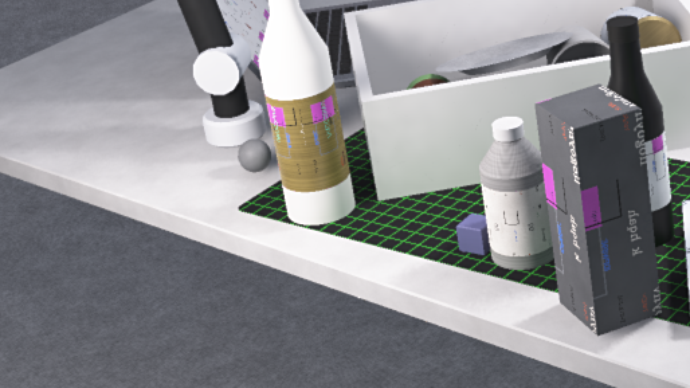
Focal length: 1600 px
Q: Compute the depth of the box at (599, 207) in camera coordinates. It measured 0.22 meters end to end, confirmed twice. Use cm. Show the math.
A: Physical span = 22.0 cm (given)
Edges: (585, 88), (615, 329)
Apparent span = √((615 - 585)² + (329 - 88)²) = 243 px
Distance from the camera = focal length × physical span / apparent span = 1600 × 22.0 / 243 = 144.9 cm
